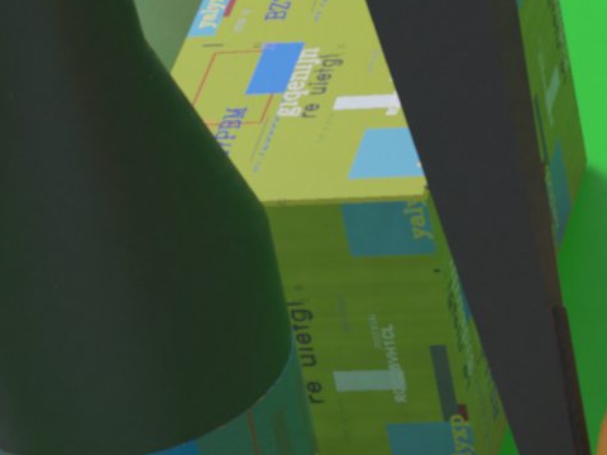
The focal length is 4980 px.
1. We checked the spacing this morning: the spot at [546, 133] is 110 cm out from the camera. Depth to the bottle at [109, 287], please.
The camera is 84.5 cm from the bottle at [109, 287].
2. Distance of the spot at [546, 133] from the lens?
The camera is 110 cm from the spot at [546, 133].
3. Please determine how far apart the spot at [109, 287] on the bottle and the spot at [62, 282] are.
Straight line: 0.8 cm.
